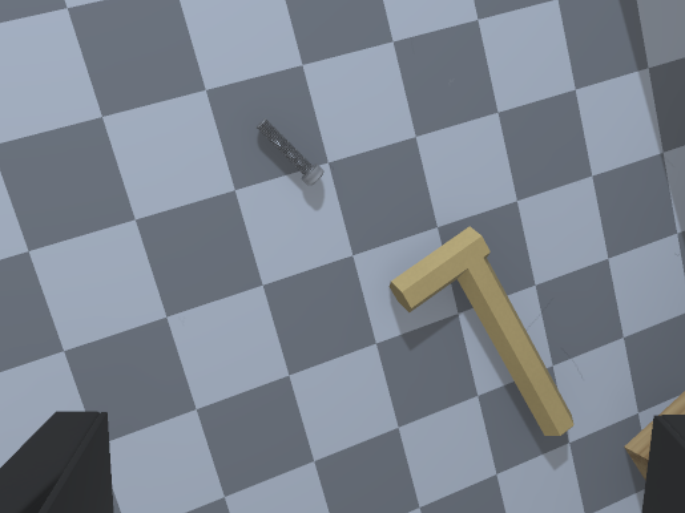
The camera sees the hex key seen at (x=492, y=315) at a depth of 0.182 meters.
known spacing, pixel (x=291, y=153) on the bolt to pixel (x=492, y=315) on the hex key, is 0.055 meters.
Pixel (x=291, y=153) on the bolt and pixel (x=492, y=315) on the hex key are 0.055 meters apart.
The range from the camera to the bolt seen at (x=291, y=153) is 0.155 meters.
